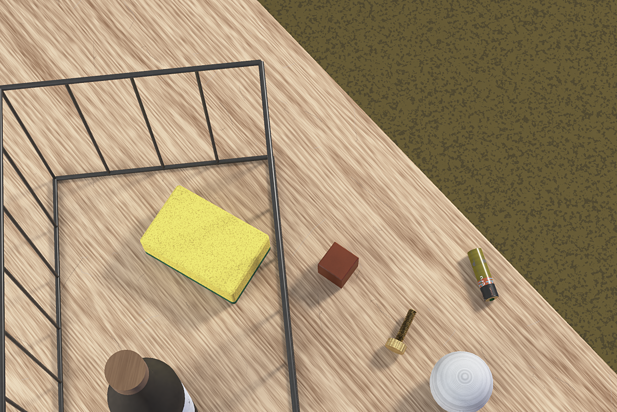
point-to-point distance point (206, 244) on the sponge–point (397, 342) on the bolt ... 20.1 cm.
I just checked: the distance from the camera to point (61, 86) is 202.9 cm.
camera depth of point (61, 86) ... 202.9 cm.
